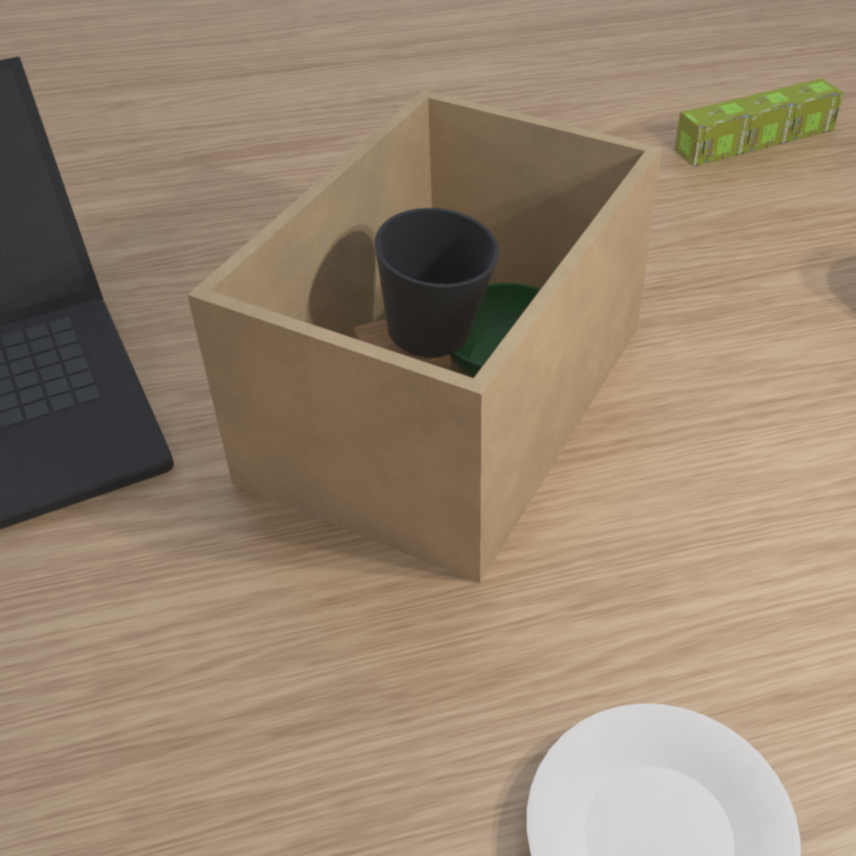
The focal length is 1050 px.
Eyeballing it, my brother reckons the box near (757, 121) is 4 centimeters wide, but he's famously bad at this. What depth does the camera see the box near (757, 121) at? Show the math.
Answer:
Actual span: about 5.5 cm
Edge pixels: (752, 95), (765, 147)
Span in the image = sqrt((765 - 752)^2 + (147 - 95)^2) = 54 px
Depth = focal length * actual span / span in the image = 1050 * 5.5 / 54 = 106.9 cm
